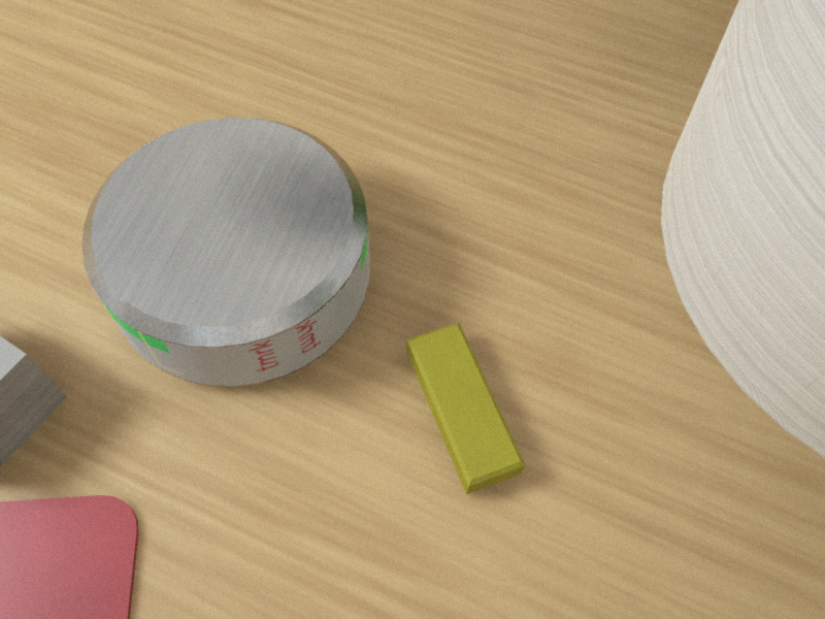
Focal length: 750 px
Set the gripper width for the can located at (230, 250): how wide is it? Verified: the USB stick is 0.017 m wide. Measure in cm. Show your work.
Distance from the camera ≈ 22.2 cm
Opposite edges: (118, 326), (352, 170)
Apparent size = sqrt((352 - 118)^2 + (326 - 170)^2) = 281 px
Real size = distance from the camera * apparent size / focal length = 22.2 * 281 / 750 = 8.3 cm
